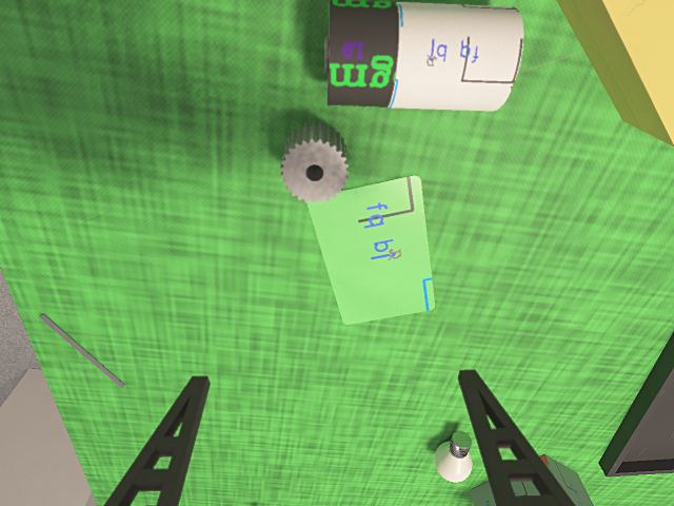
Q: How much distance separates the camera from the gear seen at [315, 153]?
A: Approx. 15.3 cm.
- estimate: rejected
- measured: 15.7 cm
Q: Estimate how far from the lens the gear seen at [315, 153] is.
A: 15.7 cm.
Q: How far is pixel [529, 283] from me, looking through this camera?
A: Approx. 22.7 cm.
